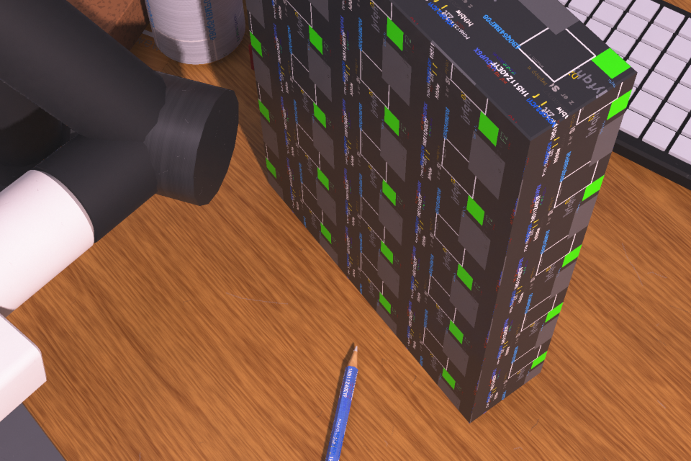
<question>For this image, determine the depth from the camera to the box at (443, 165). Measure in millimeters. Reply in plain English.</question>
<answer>It's roughly 504 millimeters from the lens.</answer>
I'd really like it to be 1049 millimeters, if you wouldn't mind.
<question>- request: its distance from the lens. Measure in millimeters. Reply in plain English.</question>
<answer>I'd estimate 504 millimeters.</answer>
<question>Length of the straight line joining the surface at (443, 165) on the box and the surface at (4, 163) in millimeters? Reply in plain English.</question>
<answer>Close to 337 millimeters.</answer>
